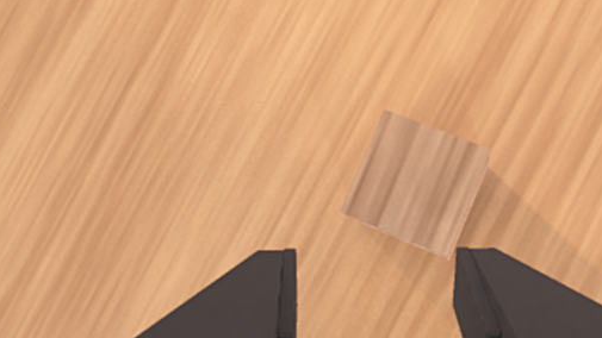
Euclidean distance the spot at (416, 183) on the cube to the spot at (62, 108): 0.098 metres.
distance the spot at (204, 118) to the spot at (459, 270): 0.084 metres.
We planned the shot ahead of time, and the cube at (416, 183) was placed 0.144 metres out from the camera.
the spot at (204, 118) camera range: 0.179 metres.
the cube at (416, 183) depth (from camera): 0.144 metres.
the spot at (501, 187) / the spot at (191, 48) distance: 0.08 metres.
